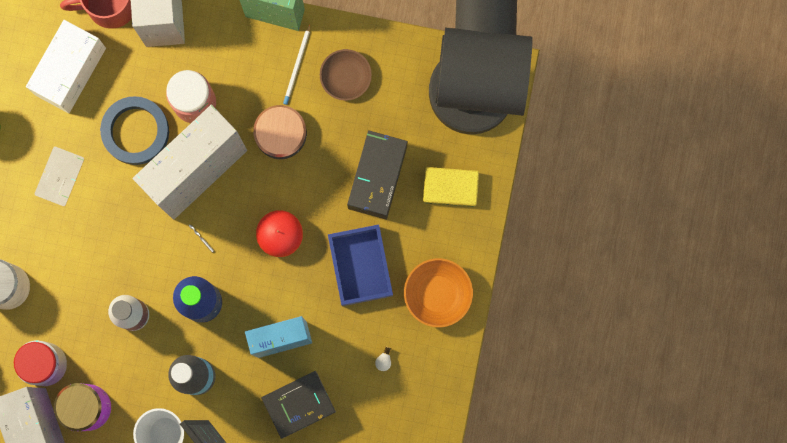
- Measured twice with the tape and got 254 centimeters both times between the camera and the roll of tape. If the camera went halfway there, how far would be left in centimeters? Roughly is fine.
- 127 centimeters
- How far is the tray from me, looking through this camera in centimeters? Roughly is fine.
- roughly 254 centimeters
